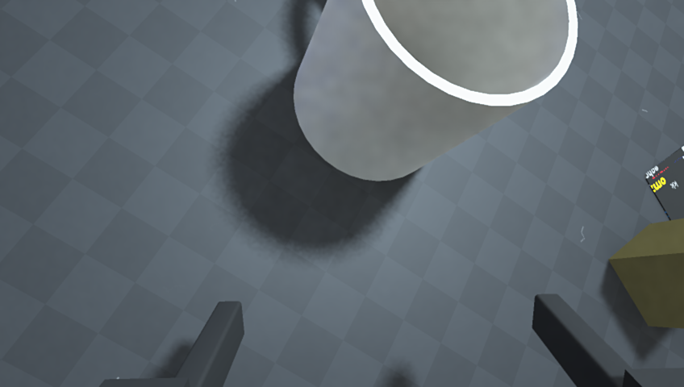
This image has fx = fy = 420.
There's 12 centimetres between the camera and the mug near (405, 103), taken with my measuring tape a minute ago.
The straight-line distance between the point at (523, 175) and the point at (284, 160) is 12 centimetres.
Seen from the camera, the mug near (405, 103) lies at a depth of 12 centimetres.
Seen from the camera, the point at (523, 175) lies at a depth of 21 centimetres.
